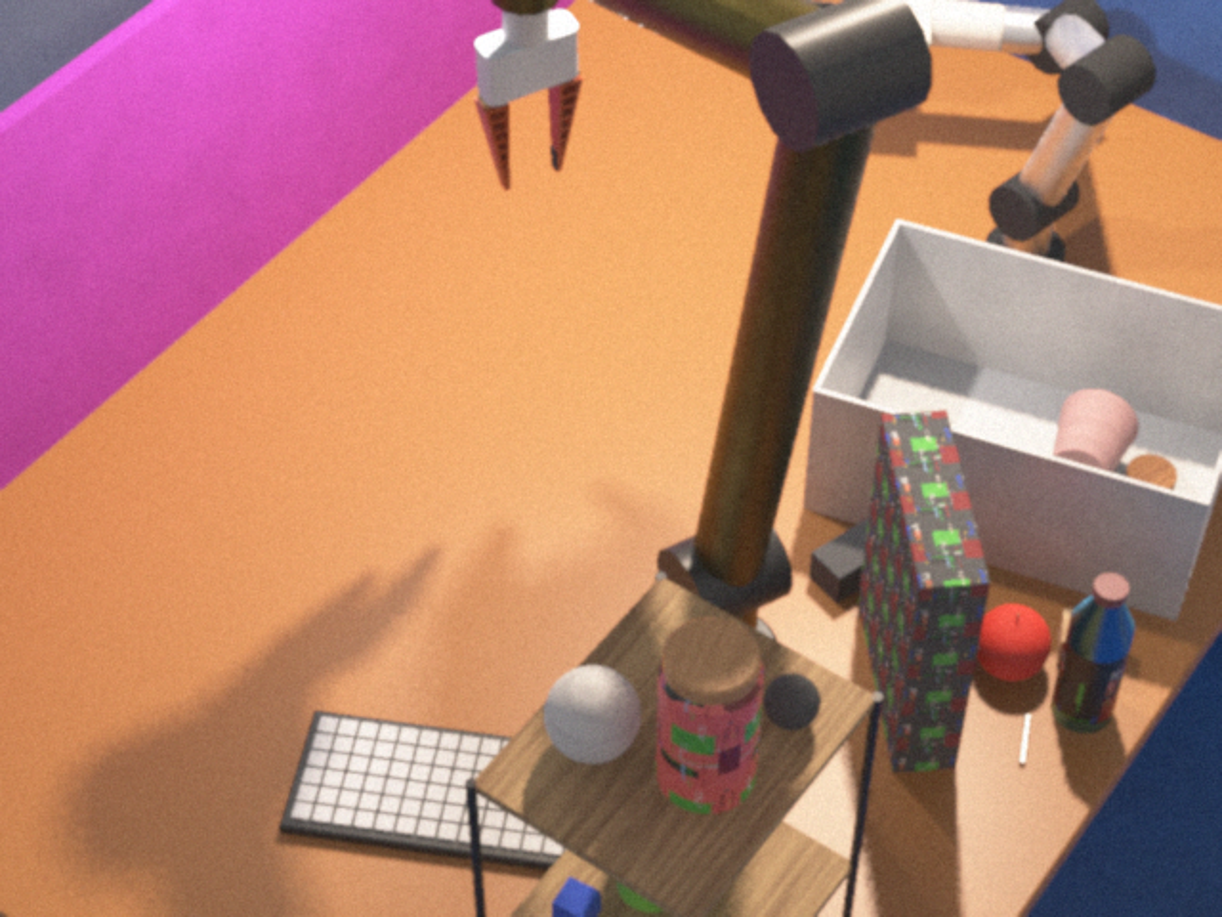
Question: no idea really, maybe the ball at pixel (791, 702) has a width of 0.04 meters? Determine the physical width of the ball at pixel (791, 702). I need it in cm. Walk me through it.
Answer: Distance ≈ 164.3 cm
Edge pixels: (772, 682), (811, 721)
Size in the image = sqrt((811 - 772)^2 + (721 - 682)^2) = 55 px
Focal length ≈ 2380 px
Physical size = distance * size in the image / focal length = 164.3 * 55 / 2380 = 3.8 cm
